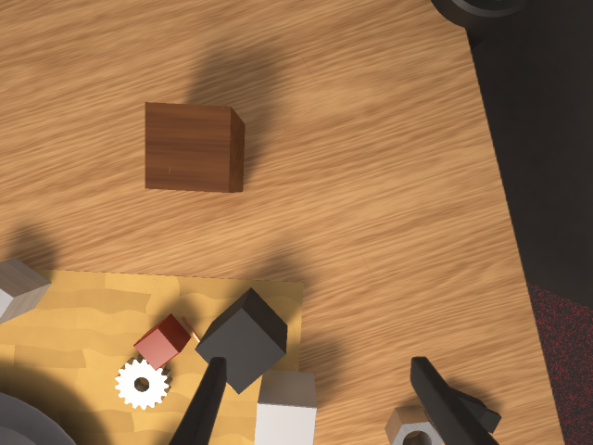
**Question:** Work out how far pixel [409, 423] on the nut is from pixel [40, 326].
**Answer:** around 12.9 inches

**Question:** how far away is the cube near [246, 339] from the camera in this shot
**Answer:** around 8.9 inches

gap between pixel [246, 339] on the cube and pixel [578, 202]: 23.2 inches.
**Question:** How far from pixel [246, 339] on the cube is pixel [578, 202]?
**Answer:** 23.2 inches

